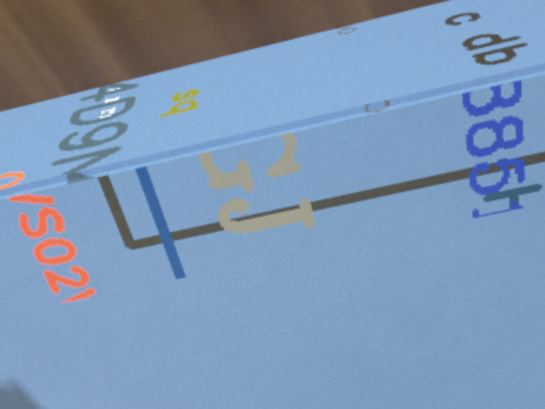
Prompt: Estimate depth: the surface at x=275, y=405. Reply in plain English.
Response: The range from the camera to the surface at x=275, y=405 is 5 inches.

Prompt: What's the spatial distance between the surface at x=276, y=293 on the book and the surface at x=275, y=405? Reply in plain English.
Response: In the real scene, the surface at x=276, y=293 on the book and the surface at x=275, y=405 are separated by 1 inch, point to point.

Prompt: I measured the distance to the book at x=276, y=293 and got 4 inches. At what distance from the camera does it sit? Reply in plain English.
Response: Relative to the camera, the book at x=276, y=293 sits at a depth of 4 inches.

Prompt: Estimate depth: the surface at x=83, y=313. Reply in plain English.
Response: Measured from the camera, the surface at x=83, y=313 is 4 inches away.

